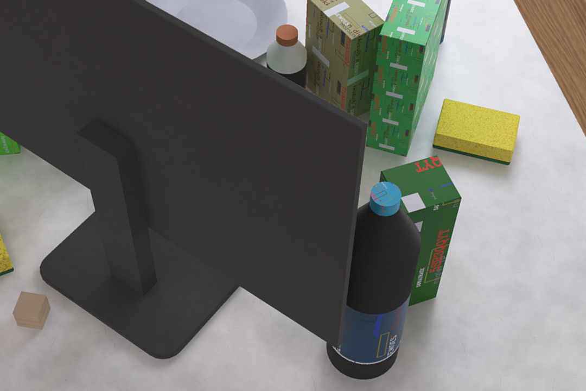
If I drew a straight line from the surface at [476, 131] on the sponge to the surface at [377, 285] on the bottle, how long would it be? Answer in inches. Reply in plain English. The 3D distance between the surface at [476, 131] on the sponge and the surface at [377, 285] on the bottle comes to 17.5 in.
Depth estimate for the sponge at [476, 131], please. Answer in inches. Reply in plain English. In camera coordinates, the sponge at [476, 131] has a depth of 54.4 in.
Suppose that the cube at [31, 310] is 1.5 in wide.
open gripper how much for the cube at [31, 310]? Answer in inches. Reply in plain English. The span of the cube at [31, 310] from edge to edge is 1.5 in.
